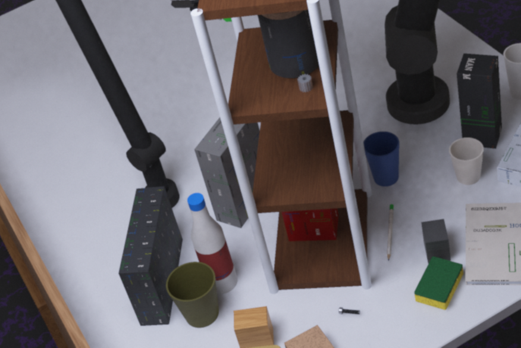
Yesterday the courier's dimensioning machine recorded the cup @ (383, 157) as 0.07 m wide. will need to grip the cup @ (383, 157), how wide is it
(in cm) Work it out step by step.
True size ≈ 7.0 cm (given)
So the width is 7.0 cm.
